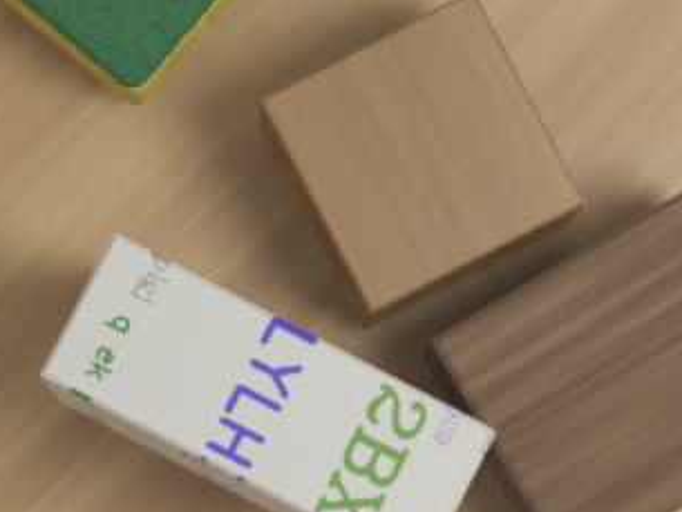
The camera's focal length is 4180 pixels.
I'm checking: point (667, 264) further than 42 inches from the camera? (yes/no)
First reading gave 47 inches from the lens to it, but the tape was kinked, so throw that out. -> no
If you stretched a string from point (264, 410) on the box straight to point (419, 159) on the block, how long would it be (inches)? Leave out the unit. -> 3
